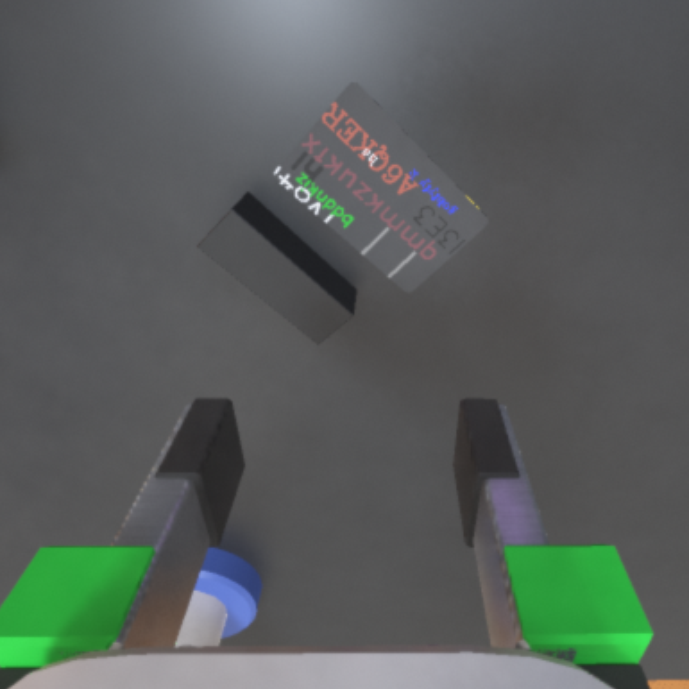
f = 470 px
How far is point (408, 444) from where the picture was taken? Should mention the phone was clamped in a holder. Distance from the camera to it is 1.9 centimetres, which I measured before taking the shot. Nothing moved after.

About 29.4 centimetres, going by the photo. Is 1.9 centimetres a typo?

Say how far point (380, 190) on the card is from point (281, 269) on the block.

5.6 centimetres

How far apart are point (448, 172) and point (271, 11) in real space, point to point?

9.3 centimetres

